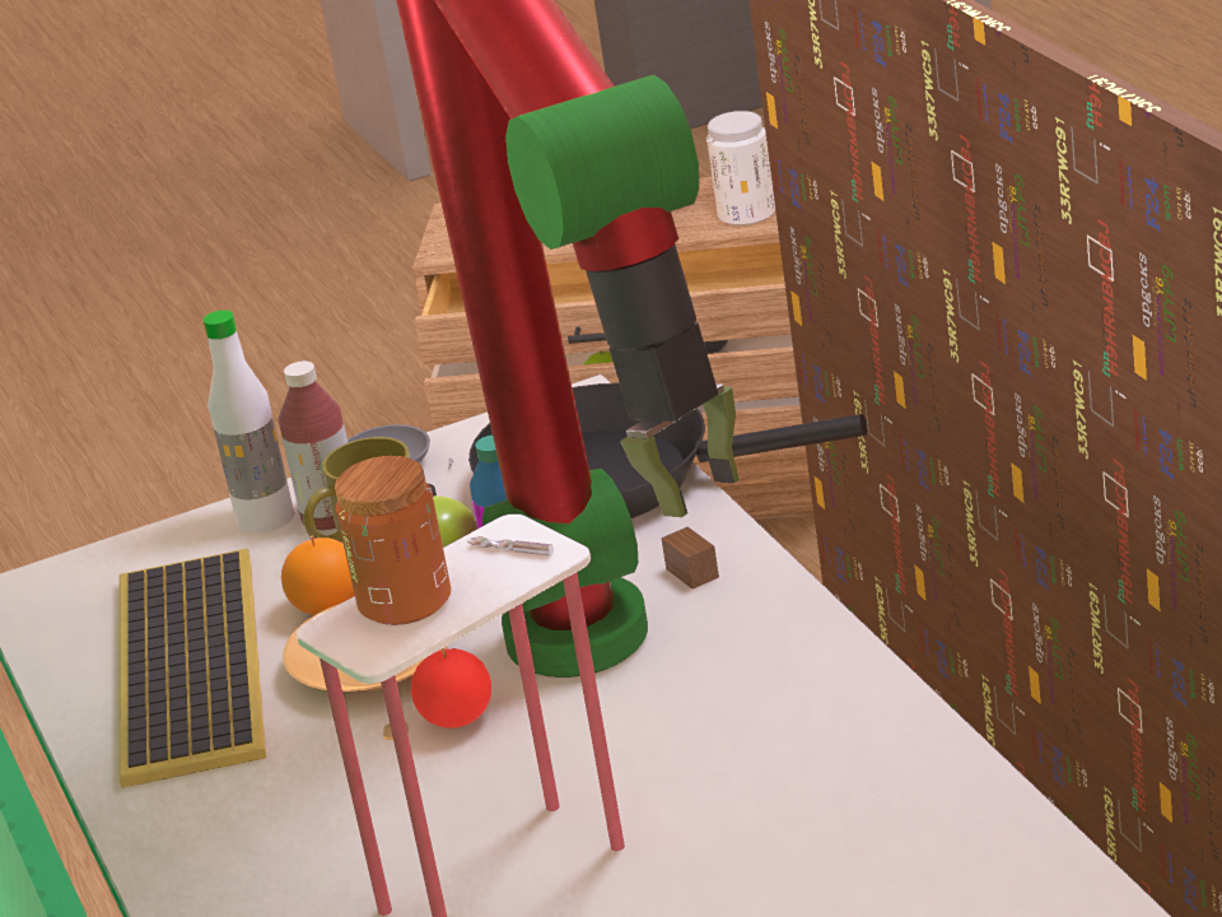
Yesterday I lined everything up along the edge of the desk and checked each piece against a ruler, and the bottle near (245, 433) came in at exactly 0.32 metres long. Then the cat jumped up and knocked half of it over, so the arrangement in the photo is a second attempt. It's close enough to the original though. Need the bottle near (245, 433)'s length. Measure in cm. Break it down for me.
Real size ≈ 32.0 cm (from the question)
There's nothing to calculate: the length is 32.0 cm.
